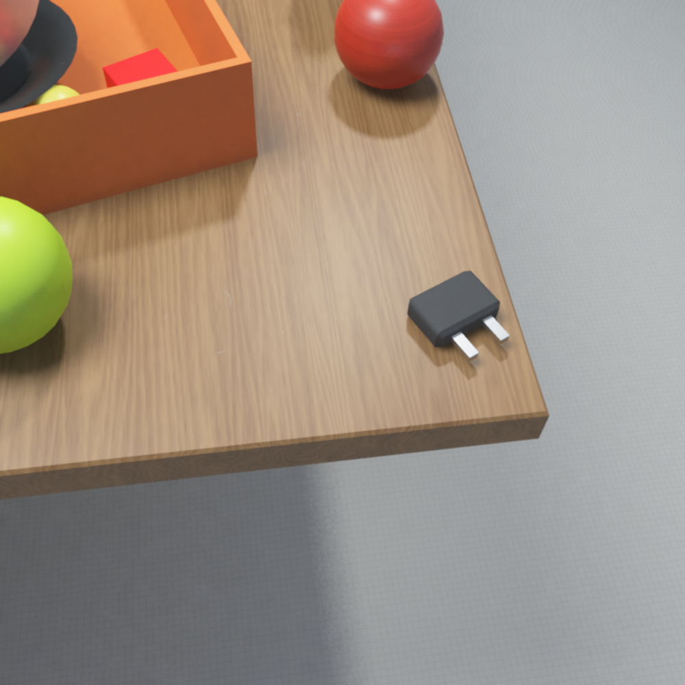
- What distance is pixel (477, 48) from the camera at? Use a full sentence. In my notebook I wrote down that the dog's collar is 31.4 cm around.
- Pixel (477, 48) has a depth from the camera of 207.3 cm.
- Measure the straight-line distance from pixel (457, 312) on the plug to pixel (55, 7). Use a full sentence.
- The Euclidean distance from pixel (457, 312) on the plug to pixel (55, 7) measures 35.4 cm.
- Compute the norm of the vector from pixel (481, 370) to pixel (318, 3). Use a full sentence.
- Going straight from pixel (481, 370) to pixel (318, 3) covers 35.6 cm.
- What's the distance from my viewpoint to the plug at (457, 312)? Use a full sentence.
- Along the camera's viewing axis, the plug at (457, 312) is 46.9 cm out.
